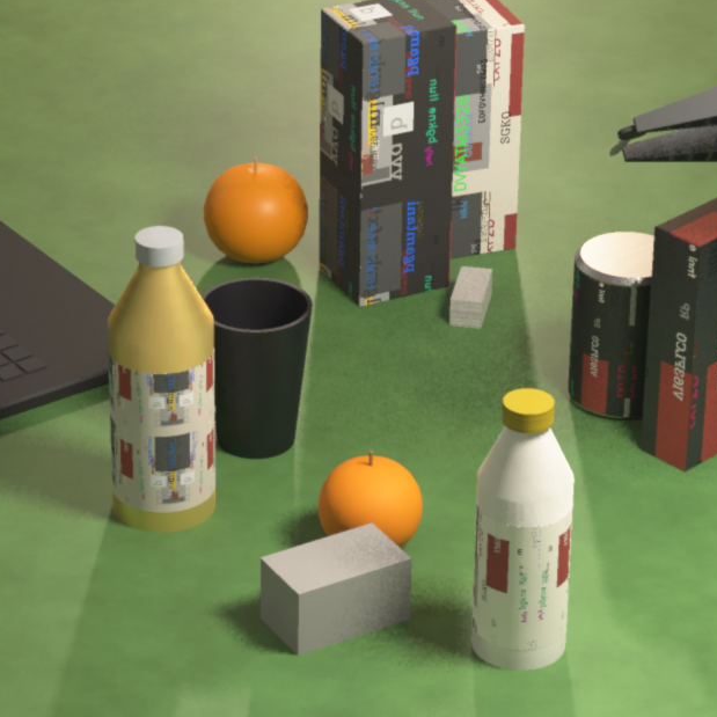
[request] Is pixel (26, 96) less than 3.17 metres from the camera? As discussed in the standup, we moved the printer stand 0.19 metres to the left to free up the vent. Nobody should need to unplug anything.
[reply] Yes
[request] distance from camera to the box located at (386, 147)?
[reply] 2.34 metres
